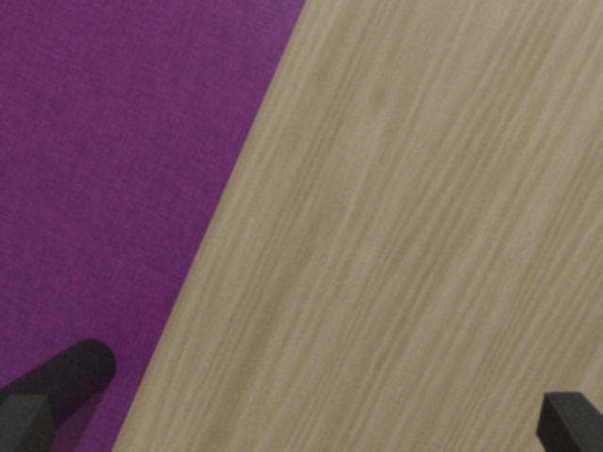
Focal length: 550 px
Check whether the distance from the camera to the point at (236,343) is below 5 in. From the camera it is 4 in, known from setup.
Yes.
